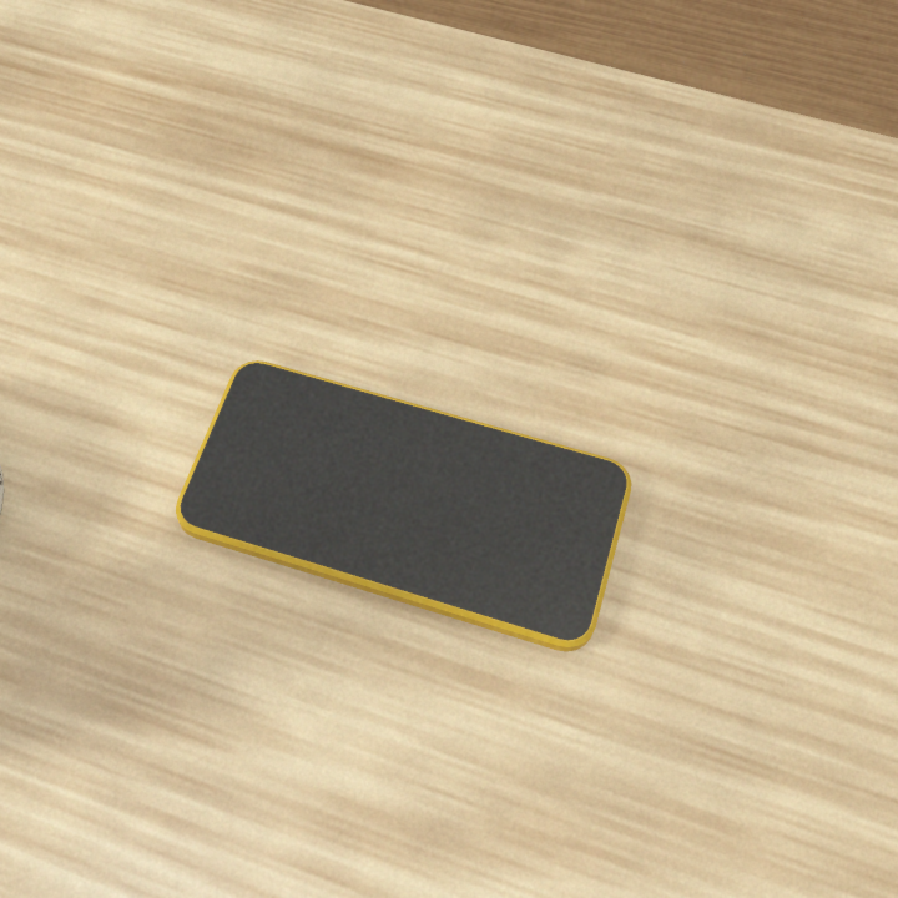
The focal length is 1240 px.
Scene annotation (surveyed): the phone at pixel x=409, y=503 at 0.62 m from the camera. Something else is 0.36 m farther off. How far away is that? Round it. 0.98 m
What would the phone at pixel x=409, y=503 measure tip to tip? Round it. approx. 0.21 m
